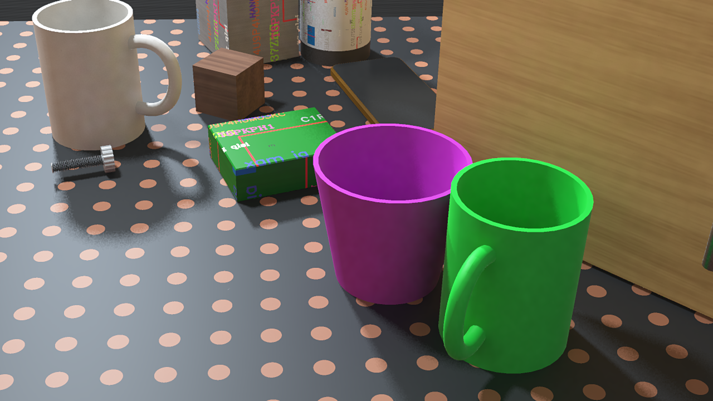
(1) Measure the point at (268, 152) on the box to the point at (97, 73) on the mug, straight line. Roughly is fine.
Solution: 14 centimeters
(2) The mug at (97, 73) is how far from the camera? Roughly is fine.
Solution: 66 centimeters
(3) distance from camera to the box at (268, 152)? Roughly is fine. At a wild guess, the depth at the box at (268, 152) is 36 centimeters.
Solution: 64 centimeters
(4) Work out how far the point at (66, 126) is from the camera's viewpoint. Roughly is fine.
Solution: 69 centimeters
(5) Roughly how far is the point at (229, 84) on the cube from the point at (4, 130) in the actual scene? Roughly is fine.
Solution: 18 centimeters
